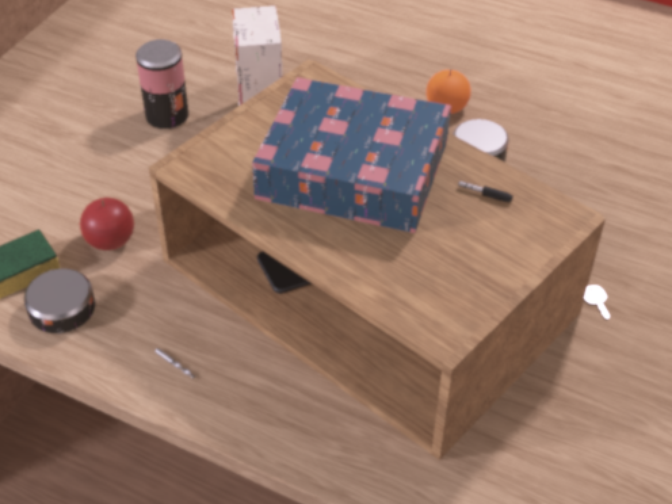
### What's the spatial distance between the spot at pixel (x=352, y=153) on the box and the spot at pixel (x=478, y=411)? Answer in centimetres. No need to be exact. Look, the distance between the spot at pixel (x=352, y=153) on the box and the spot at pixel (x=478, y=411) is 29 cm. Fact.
29 cm

